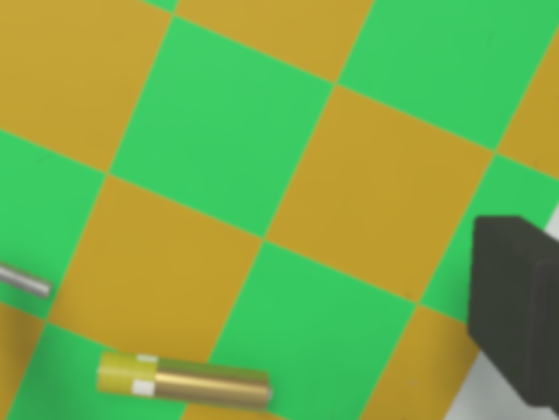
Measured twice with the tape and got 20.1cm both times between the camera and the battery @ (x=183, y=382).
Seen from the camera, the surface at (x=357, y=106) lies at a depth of 19.6cm.
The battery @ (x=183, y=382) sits 20.1cm from the camera.
